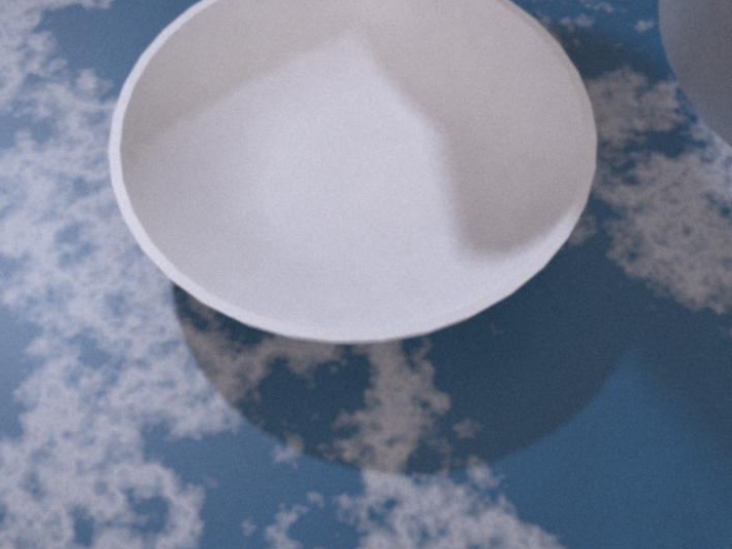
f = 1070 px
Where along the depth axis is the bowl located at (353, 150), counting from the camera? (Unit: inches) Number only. 12.9
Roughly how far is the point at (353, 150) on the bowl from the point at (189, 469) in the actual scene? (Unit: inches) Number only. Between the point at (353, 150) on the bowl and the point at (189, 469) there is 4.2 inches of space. 4.2
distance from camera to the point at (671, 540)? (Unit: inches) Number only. 10.2
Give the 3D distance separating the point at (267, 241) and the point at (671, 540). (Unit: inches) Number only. 5.2
